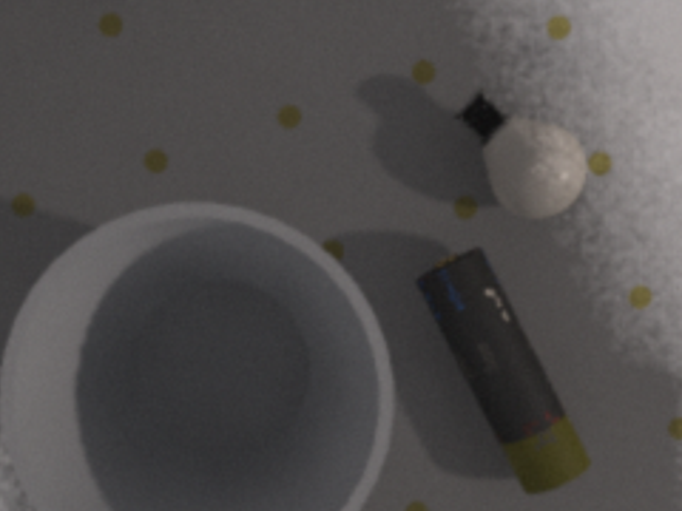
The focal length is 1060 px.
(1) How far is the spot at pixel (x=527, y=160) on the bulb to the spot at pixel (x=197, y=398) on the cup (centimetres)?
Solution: 11.5 cm
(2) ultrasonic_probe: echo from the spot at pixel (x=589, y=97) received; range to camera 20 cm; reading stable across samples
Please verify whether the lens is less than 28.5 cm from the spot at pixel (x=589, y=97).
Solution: yes
